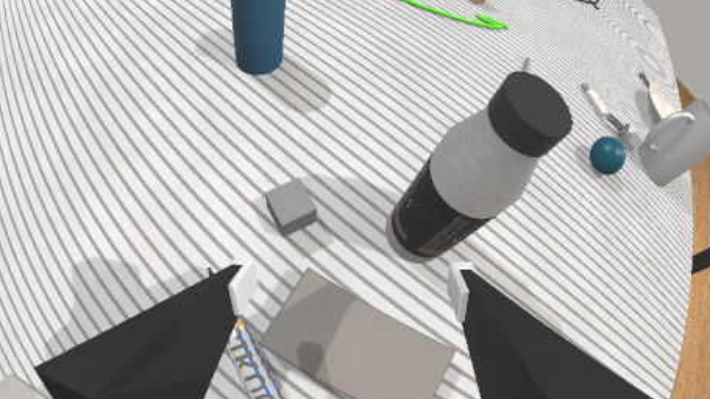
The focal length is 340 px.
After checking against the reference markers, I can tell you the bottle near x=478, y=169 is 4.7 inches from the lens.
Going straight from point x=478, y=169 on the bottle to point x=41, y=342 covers 10.9 inches.
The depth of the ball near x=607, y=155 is 9.9 inches.
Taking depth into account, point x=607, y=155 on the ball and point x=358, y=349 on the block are 11 inches apart.
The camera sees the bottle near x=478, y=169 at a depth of 4.7 inches.
